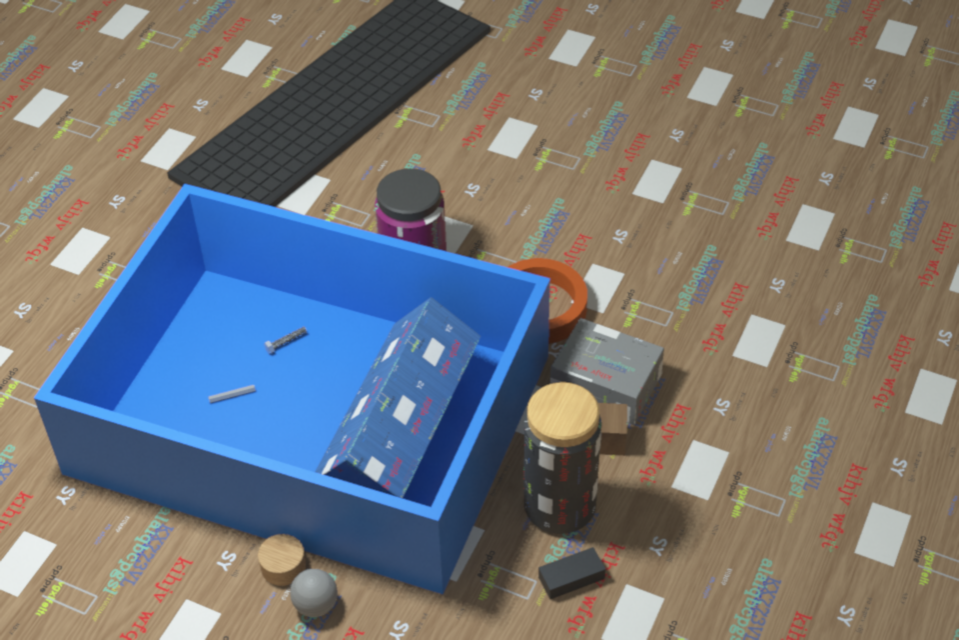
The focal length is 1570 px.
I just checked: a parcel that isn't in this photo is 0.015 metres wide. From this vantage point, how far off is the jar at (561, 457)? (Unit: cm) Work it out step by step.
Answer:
Actual span: about 6.6 cm
Opposite edges: (525, 457), (599, 459)
Span in pixels = sqrt((599 - 525)^2 + (459 - 457)^2) = 74 px
Depth = focal length * actual span / span in pixels = 1570 * 6.6 / 74 = 140.0 cm
